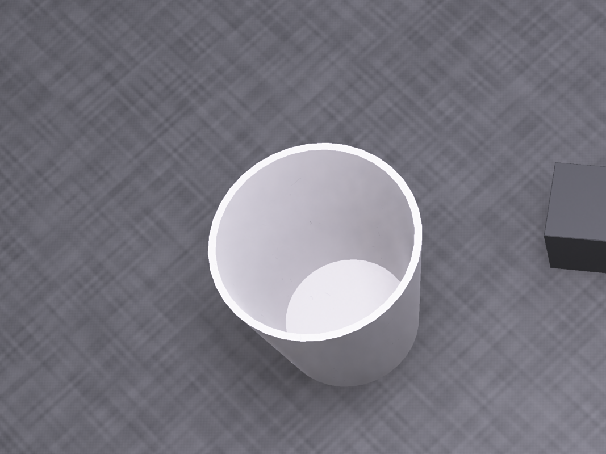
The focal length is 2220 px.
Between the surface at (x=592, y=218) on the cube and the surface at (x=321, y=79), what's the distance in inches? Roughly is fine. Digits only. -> 6
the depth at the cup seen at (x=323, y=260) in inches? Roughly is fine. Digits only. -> 38
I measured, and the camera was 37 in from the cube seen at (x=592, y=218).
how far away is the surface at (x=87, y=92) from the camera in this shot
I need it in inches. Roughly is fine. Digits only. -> 41
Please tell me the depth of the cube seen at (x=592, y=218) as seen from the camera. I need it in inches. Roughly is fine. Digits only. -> 37
